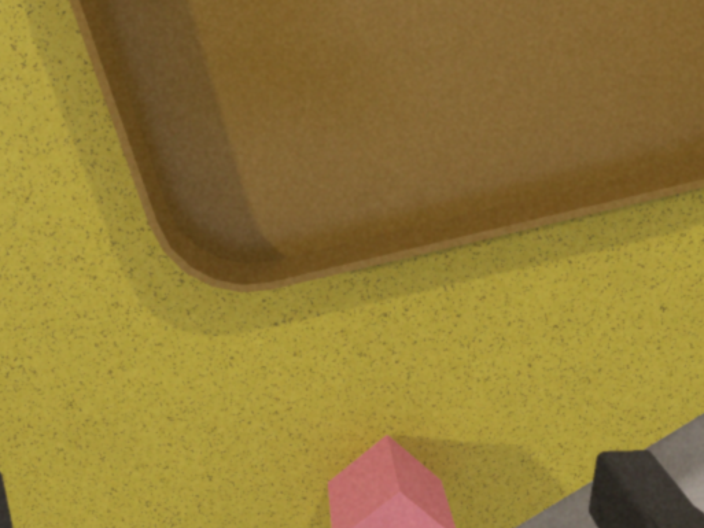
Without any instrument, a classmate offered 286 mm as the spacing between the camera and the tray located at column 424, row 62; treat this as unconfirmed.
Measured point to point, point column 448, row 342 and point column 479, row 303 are 21 mm apart.
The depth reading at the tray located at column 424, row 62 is 246 mm.
